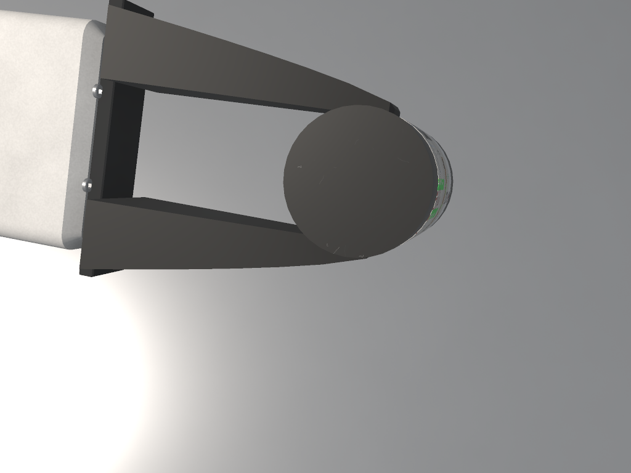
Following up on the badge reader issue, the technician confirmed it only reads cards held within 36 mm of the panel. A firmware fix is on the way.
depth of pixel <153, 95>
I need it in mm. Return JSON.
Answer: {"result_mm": 460}
